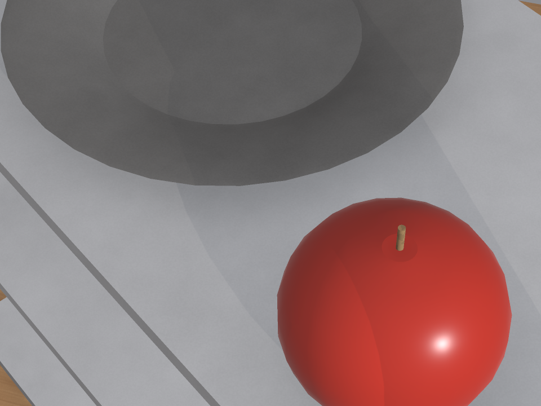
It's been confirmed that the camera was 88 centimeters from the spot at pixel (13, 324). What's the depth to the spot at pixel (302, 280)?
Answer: Approximately 42.5 centimeters.
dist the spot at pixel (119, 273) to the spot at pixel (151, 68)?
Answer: Approximately 12.3 centimeters.
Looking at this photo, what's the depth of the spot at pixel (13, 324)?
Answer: 88 centimeters.
